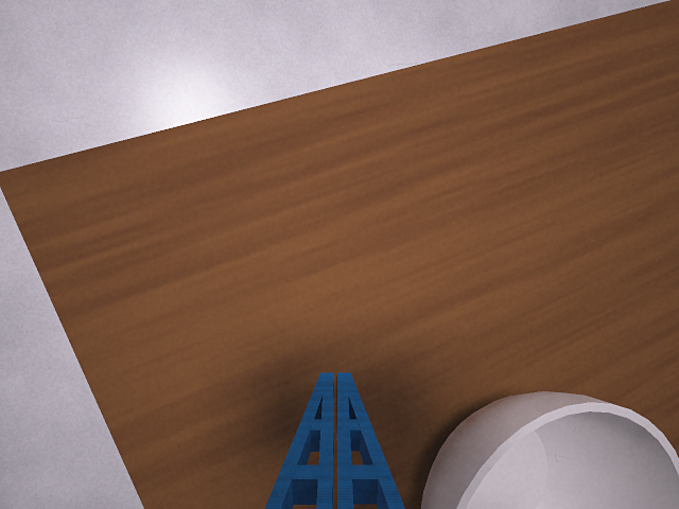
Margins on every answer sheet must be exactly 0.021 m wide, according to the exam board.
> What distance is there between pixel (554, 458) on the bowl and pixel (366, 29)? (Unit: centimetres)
Roughly 20.3 cm in a straight line.
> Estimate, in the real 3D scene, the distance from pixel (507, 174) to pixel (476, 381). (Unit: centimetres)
It comes to 9.4 cm.
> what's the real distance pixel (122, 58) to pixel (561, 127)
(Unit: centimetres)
I get 18.3 cm.
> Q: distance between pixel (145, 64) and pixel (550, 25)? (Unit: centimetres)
Close to 17.3 cm.
